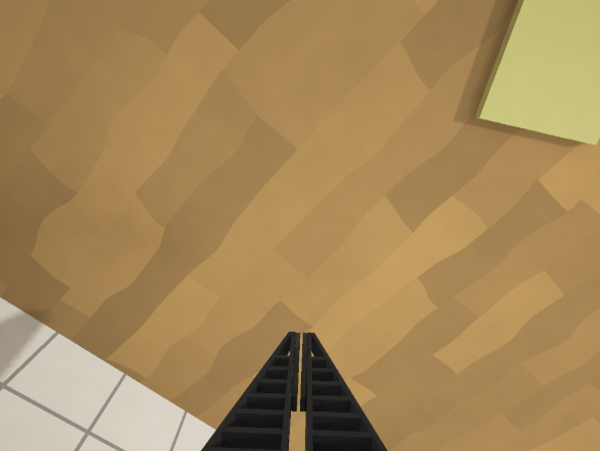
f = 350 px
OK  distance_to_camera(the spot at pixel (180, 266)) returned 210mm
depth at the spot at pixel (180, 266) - 210mm
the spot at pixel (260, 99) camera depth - 175mm
